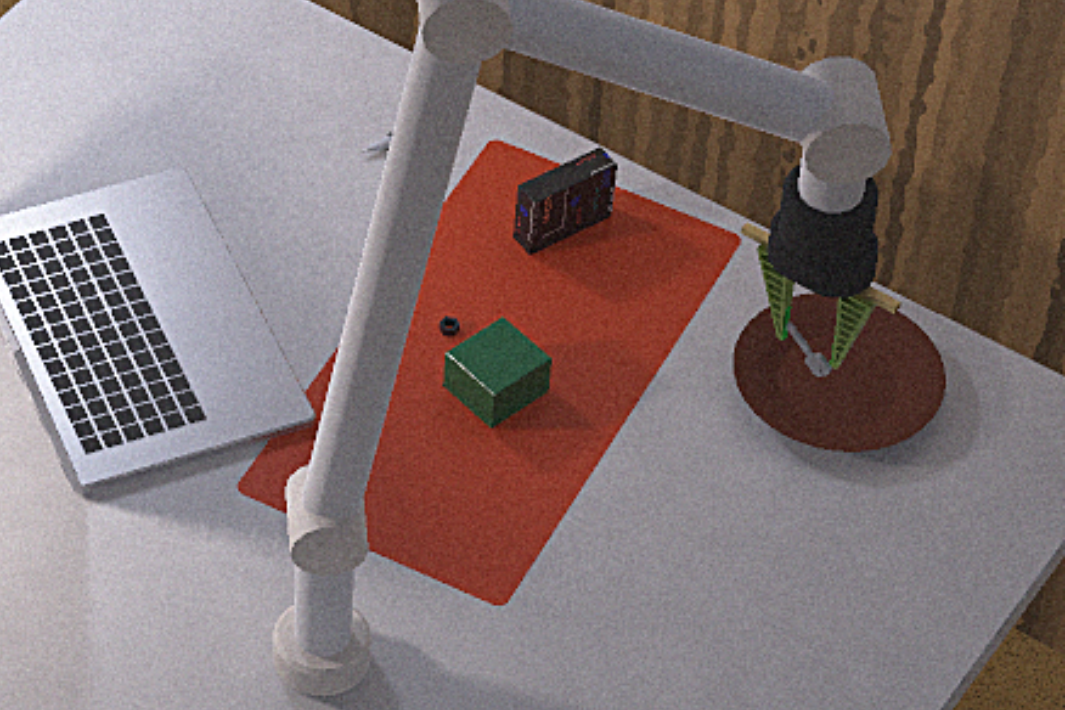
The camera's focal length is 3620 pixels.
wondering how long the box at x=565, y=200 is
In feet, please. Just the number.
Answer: 0.3
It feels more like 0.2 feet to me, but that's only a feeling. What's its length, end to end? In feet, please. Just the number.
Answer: 0.3
